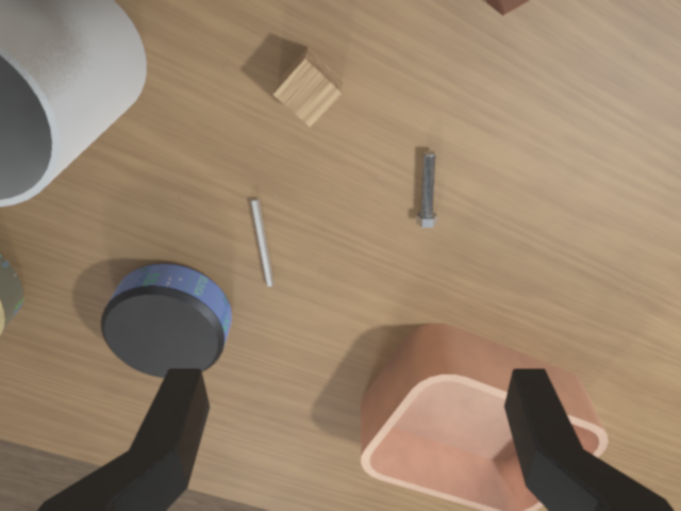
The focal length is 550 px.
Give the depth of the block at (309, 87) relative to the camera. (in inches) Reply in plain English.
Relative to the camera, the block at (309, 87) sits at a depth of 11.7 inches.
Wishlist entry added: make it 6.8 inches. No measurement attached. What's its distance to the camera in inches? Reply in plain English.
Measured from the camera, the block at (309, 87) is 11.7 inches away.
